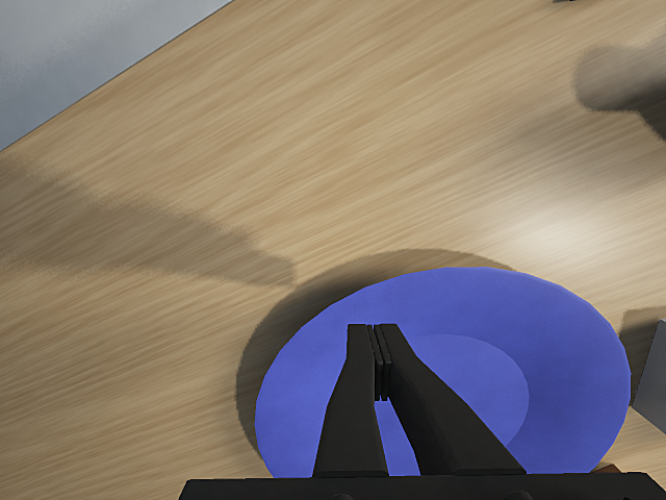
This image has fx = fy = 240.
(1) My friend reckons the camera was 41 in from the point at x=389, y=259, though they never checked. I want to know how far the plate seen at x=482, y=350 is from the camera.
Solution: 6.4 in.
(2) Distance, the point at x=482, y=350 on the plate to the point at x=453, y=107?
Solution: 6 in.
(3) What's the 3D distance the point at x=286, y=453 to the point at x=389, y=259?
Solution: 6.6 in.
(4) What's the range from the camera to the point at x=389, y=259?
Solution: 5.8 in.
